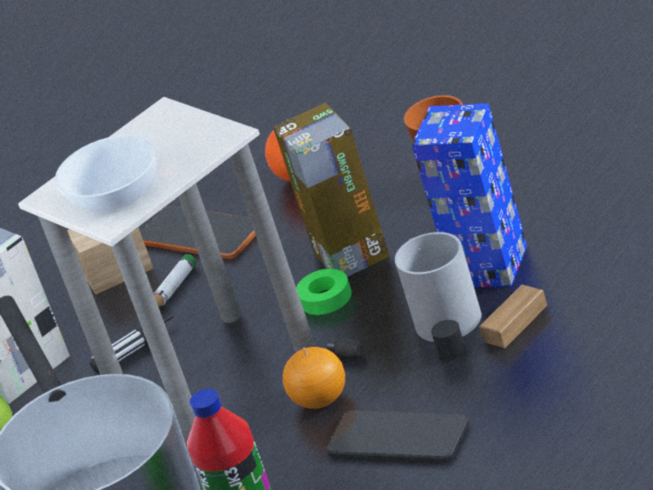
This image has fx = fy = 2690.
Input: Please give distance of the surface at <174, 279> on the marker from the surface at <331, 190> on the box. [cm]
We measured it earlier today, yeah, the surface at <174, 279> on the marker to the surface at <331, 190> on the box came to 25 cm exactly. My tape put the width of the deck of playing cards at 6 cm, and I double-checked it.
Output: 25 cm, going by the figure you gave.
